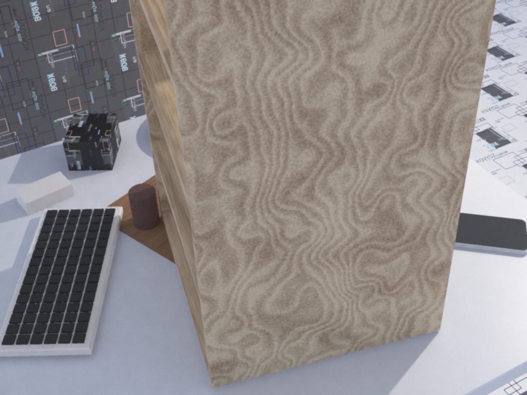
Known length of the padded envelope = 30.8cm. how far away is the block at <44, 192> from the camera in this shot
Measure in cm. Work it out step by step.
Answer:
Actual size ≈ 8.8 cm
Edges: (19, 203), (69, 182)
Size in the image = √((69 - 19)² + (203 - 182)²) = 54 px
Focal length ≈ 760 px
Distance = focal length · actual size / size in the image = 760 · 8.8 / 54 = 123.9 cm
